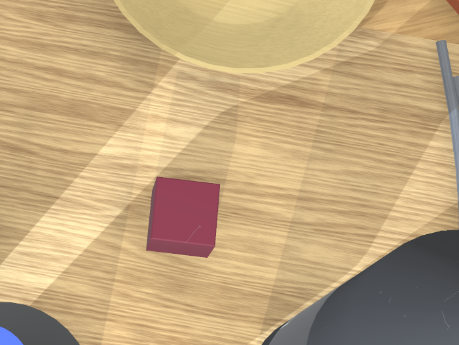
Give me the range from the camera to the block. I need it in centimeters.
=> ~63.5 cm
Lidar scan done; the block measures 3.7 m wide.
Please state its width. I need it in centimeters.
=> I think there's been a mix-up: it looks like 3.7 cm, not 3.7 m.
